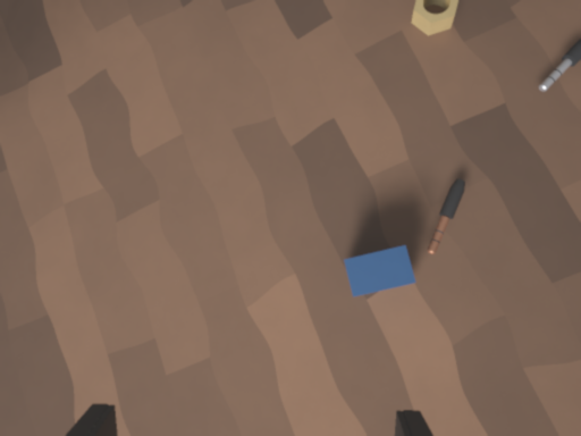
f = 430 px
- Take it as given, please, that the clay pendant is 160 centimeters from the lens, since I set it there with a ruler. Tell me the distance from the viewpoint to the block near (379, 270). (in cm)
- 29 centimeters
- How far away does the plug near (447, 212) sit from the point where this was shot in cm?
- 31 centimeters
